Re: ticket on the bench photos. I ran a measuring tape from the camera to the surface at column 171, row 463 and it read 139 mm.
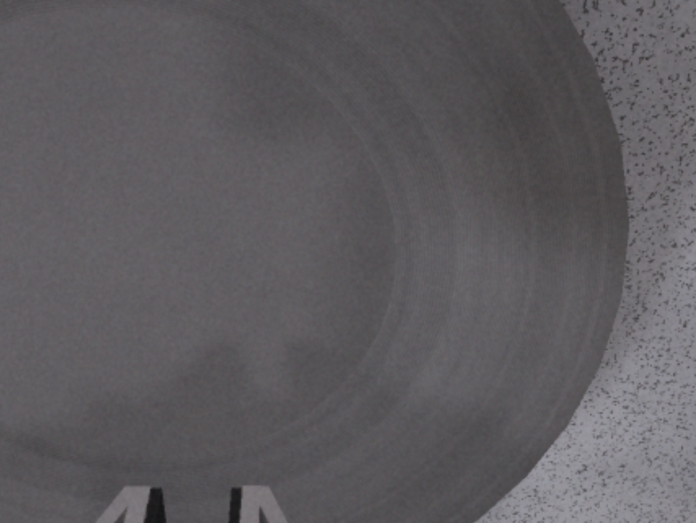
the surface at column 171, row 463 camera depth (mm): 139
